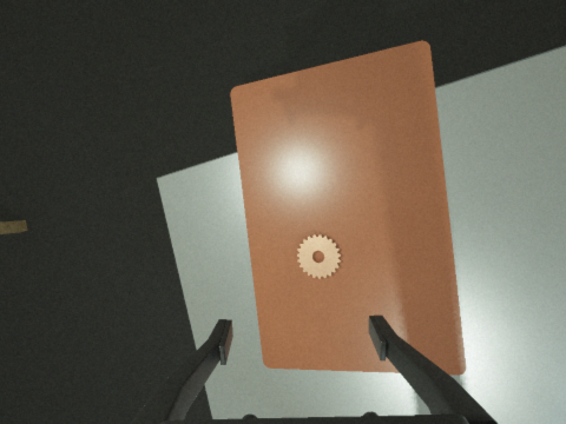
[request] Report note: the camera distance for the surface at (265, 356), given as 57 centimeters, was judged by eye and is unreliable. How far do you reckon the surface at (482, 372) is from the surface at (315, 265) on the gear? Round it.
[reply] Roughly 22 centimeters.
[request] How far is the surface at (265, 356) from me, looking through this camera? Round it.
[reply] The camera is 48 centimeters from the surface at (265, 356).
